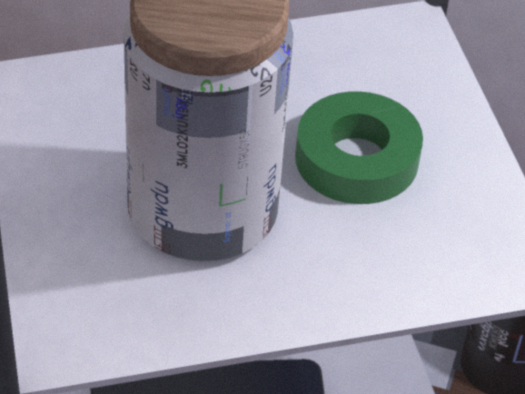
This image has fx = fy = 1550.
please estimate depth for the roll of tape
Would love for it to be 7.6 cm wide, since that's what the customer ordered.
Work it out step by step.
Actual size ≈ 6.6 cm
Endpoints: (296, 139), (419, 155)
Size in the image = √((419 - 296)² + (155 - 139)²) = 124 px
Distance from the camera = focal length · actual size / size in the image = 1550 · 6.6 / 124 = 82.5 cm
